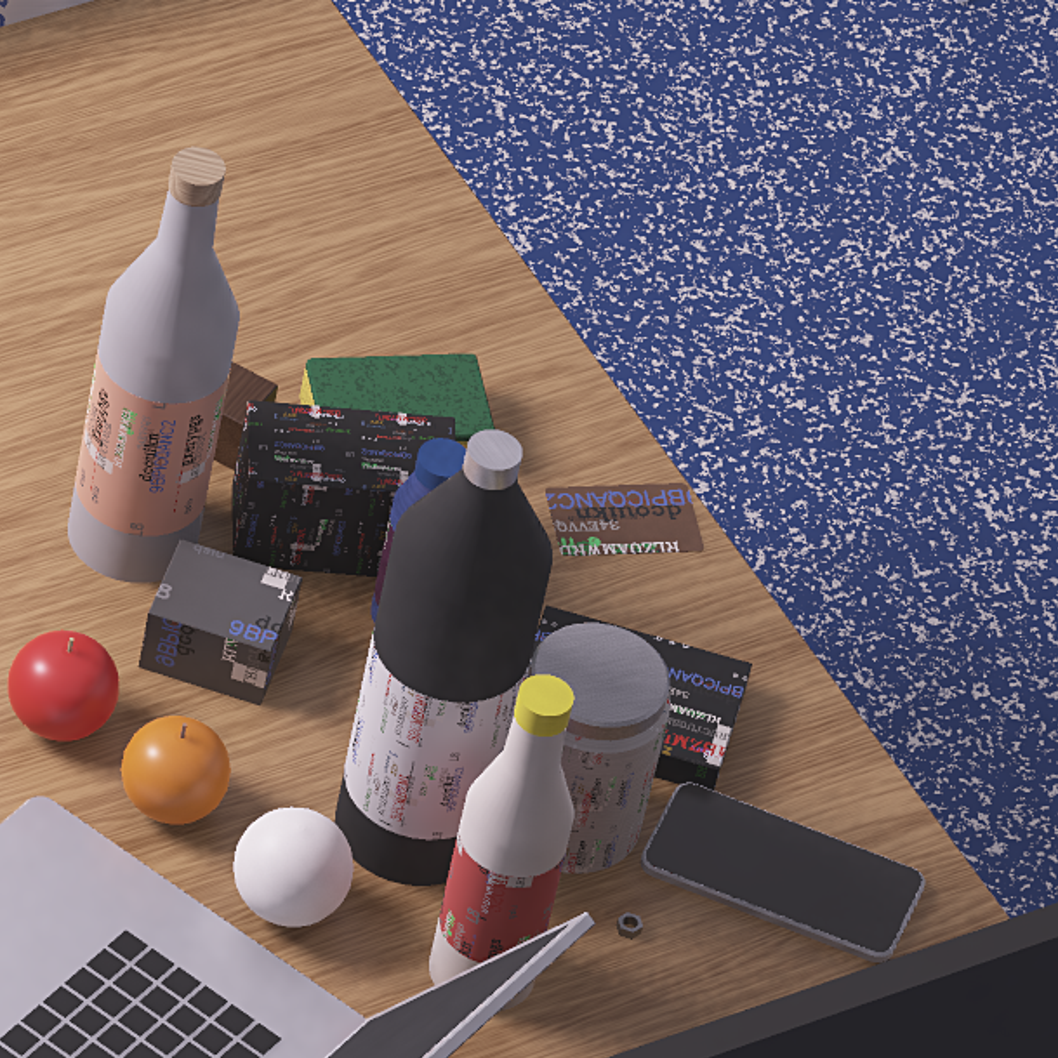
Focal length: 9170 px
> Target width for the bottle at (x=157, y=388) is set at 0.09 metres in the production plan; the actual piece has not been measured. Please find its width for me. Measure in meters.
0.07
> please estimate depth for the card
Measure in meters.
5.35
